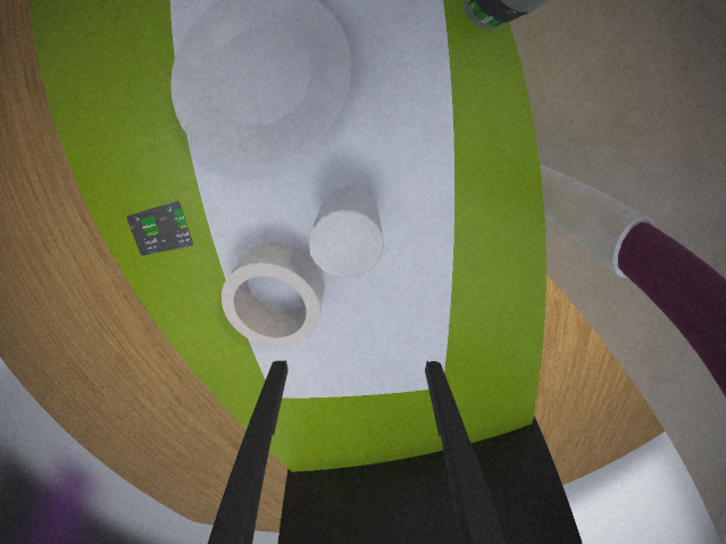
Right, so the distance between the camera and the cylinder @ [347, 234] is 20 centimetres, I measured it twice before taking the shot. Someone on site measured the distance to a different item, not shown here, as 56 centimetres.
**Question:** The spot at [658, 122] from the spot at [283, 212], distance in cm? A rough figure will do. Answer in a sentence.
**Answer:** The vector from the spot at [658, 122] to the spot at [283, 212] has a length of 46 centimetres.

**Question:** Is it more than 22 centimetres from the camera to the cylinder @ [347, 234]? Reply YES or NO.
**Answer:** NO

